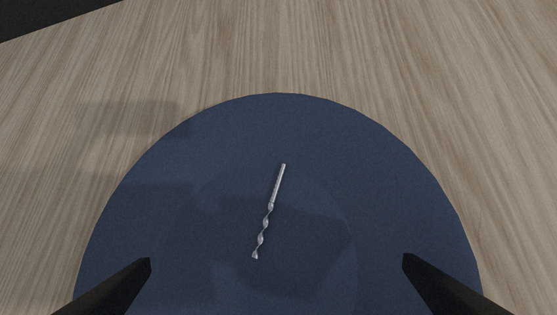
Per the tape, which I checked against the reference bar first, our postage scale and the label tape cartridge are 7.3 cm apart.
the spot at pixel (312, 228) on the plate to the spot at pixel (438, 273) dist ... 6 cm
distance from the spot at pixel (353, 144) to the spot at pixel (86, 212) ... 20 cm
